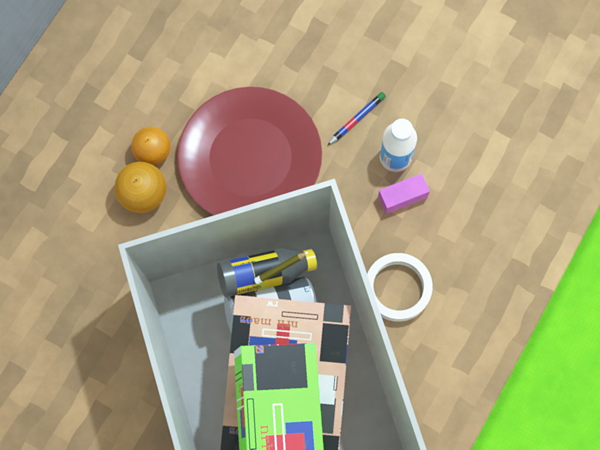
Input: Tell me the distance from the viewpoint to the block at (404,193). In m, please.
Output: about 1.6 metres
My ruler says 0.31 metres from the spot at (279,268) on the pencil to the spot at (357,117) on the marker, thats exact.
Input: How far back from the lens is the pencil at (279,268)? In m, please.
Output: about 1.33 metres
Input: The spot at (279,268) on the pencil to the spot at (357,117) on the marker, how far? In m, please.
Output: 0.31 metres
